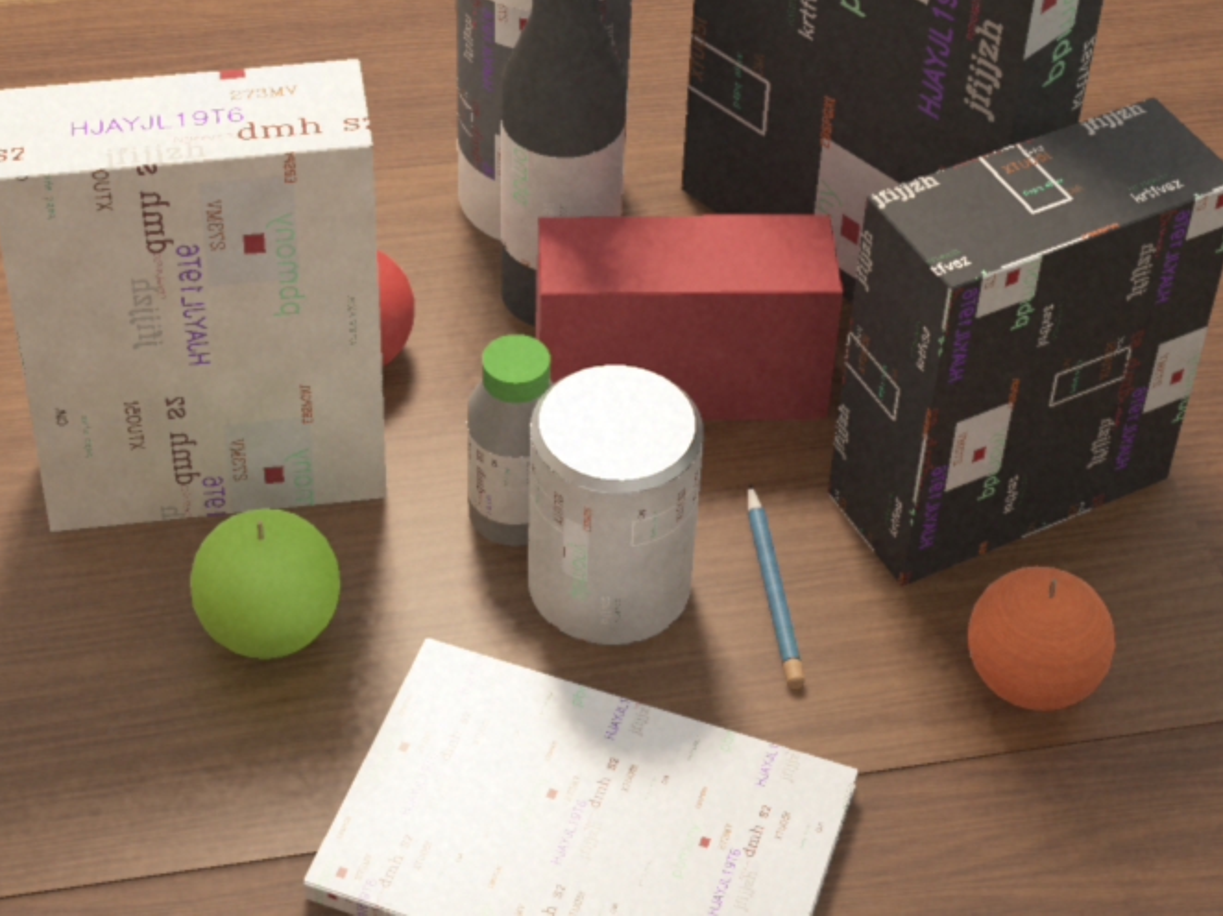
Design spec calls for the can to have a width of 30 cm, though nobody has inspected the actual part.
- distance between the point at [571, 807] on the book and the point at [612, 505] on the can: 12.7 cm
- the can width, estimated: 7.1 cm
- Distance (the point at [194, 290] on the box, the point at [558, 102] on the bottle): 20.3 cm
